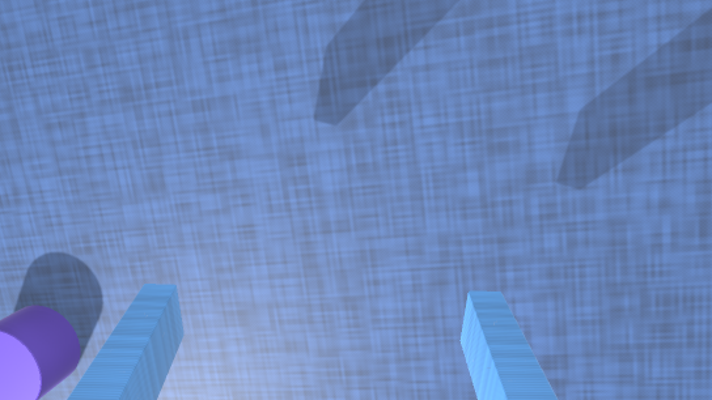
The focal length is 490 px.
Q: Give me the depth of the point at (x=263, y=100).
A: 167 mm
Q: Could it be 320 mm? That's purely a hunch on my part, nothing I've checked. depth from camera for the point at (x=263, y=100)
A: 167 mm
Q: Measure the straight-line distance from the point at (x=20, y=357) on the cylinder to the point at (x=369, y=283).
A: 131 mm
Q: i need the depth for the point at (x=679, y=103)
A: 150 mm
